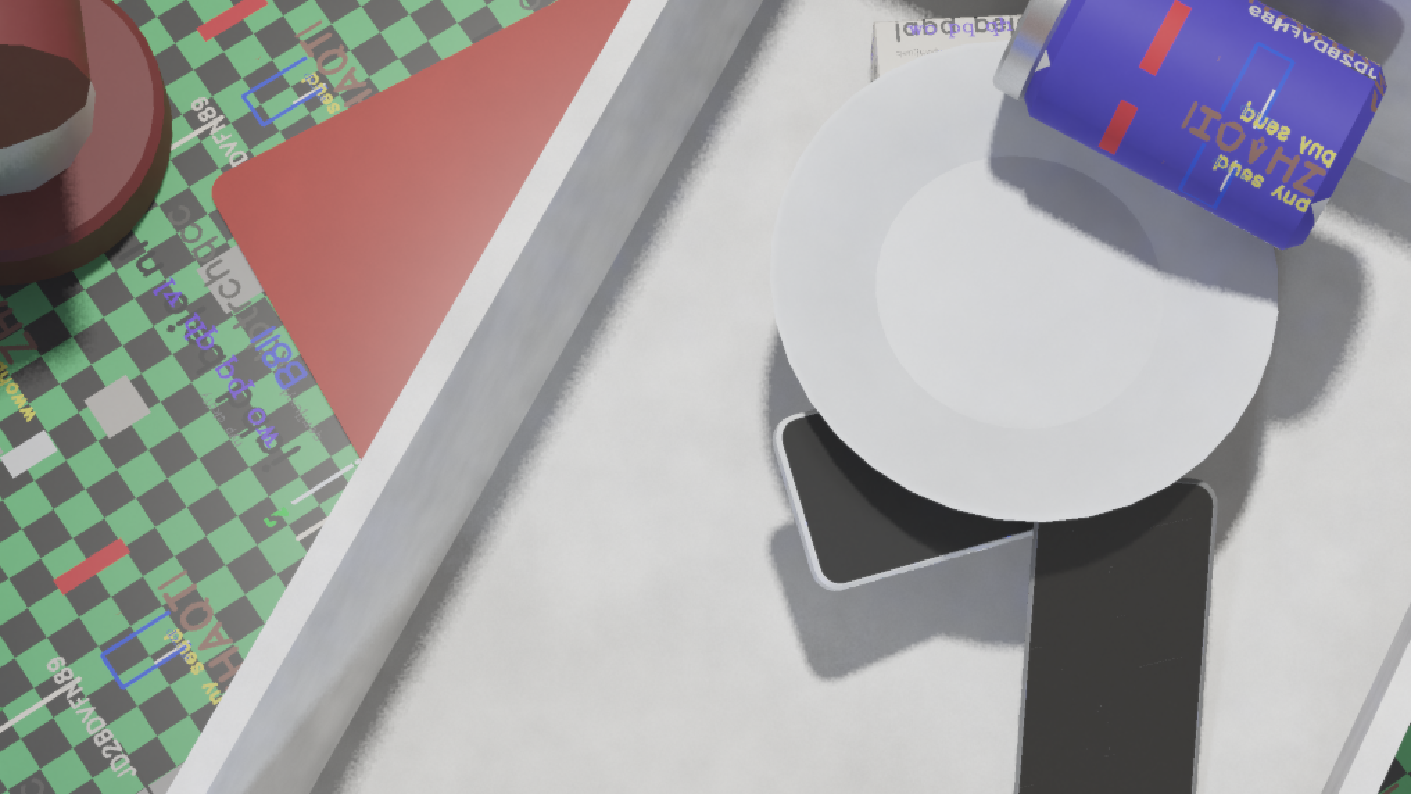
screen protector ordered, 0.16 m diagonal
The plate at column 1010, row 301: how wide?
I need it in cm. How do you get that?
Distance ≈ 158.5 cm
Endpoints: (806, 149), (1204, 459)
Size in pixels = √((1204 - 806)² + (459 - 149)²) = 504 px
Focal length ≈ 3840 px
Actual size = distance · size in pixels / focal length = 158.5 · 504 / 3840 = 20.8 cm
